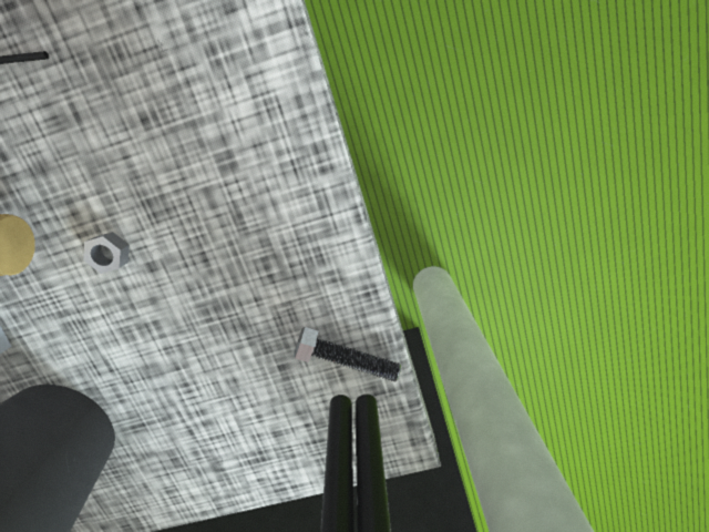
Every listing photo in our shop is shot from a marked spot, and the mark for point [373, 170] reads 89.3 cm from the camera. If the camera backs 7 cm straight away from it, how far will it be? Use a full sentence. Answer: That would be 96.3 cm.
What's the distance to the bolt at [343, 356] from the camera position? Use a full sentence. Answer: The range from the camera to the bolt at [343, 356] is 20.6 cm.
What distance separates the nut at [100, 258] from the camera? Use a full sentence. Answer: Along the camera's viewing axis, the nut at [100, 258] is 19.8 cm out.
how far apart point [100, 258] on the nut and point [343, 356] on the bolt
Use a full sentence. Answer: As the crow flies, point [100, 258] on the nut to point [343, 356] on the bolt is 12.4 cm.
